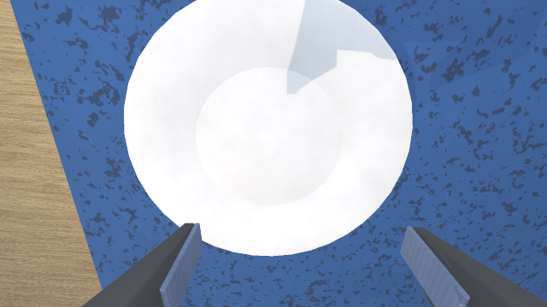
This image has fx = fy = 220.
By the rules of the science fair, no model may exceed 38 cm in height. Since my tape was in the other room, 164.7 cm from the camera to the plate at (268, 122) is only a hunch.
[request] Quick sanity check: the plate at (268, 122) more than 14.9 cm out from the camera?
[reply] Yes
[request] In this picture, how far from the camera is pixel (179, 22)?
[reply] 13.3 cm.
